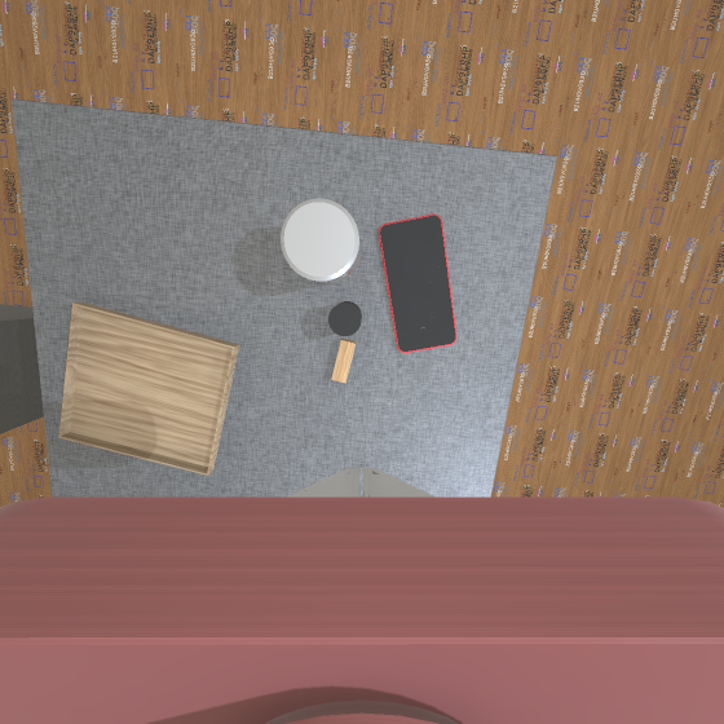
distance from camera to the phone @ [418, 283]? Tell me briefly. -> 42.7 centimetres, roughly.
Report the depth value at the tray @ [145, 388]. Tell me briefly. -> It's about 46.4 centimetres away.
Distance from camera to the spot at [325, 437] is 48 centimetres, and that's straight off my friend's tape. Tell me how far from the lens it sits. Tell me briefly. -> 48 centimetres.
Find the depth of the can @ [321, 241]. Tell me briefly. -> The camera is 32.1 centimetres from the can @ [321, 241].
